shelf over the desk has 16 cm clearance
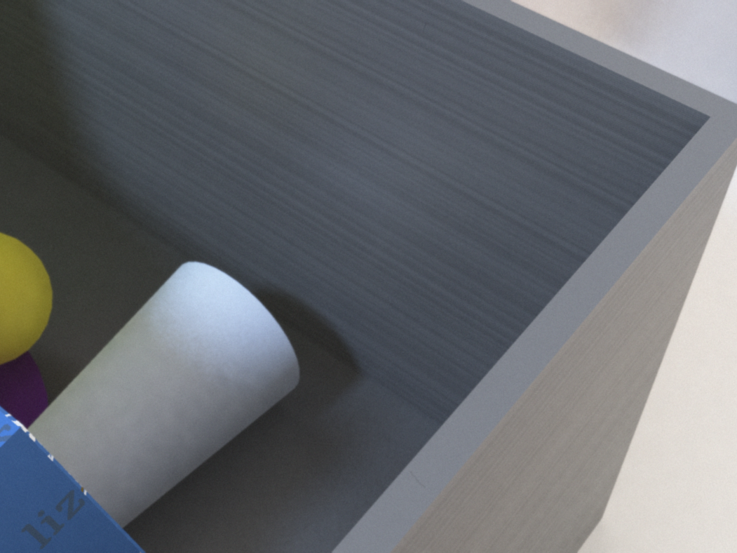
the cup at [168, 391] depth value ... 41 cm
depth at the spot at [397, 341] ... 45 cm
